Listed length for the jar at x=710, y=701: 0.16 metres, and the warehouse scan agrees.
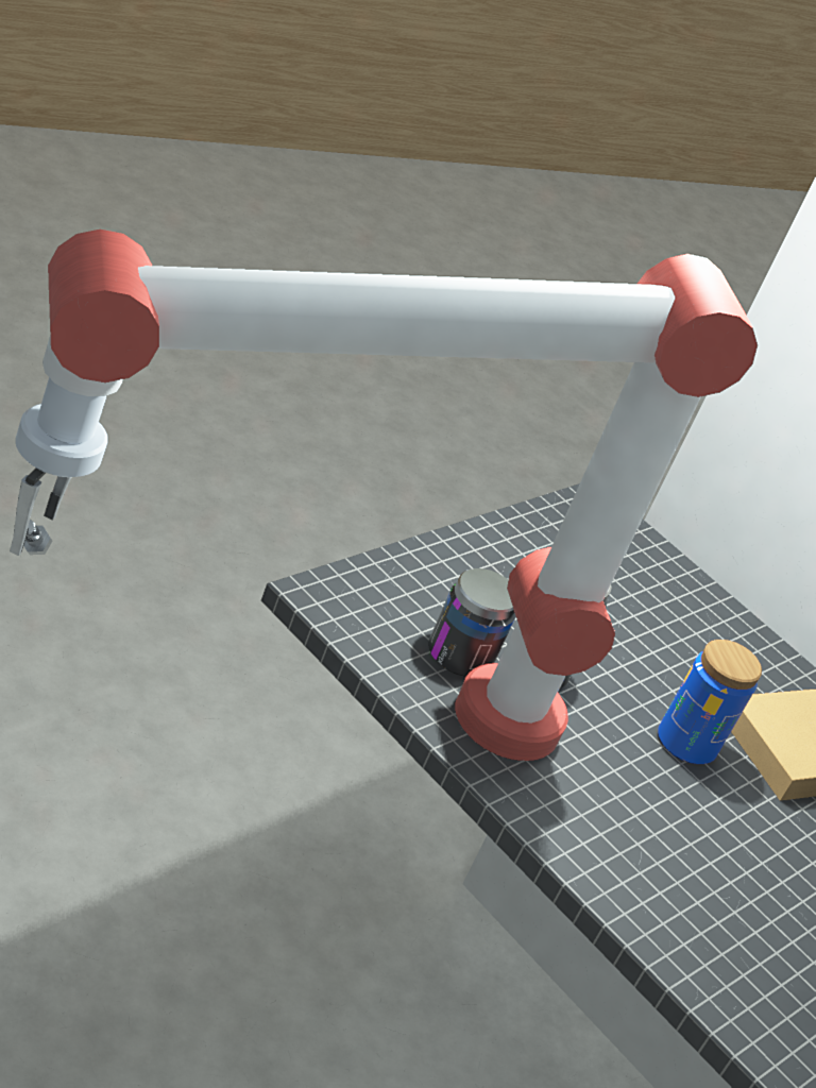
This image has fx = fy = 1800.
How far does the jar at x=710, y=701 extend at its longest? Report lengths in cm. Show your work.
Real size ≈ 16.0 cm (as stated)
So the length is 16.0 cm.
